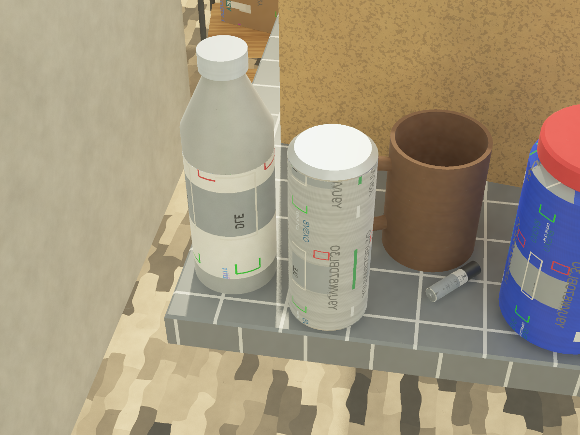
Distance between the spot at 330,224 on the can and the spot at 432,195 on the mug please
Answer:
about 0.095 meters
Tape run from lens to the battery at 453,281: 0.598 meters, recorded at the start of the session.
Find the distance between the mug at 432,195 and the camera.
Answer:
about 0.573 meters
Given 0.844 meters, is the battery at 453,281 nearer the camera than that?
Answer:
yes
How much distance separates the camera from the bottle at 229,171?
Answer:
about 0.533 meters
